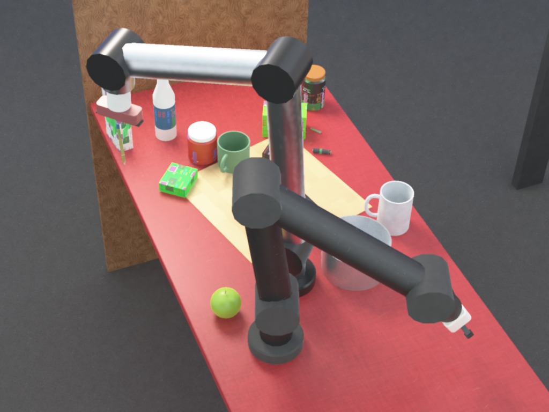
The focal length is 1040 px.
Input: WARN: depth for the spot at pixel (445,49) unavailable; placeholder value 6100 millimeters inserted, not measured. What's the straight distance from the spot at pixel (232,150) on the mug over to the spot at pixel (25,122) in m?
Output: 1.51 m
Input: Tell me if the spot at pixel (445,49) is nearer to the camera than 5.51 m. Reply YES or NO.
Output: YES
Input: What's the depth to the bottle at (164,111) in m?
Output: 2.87 m
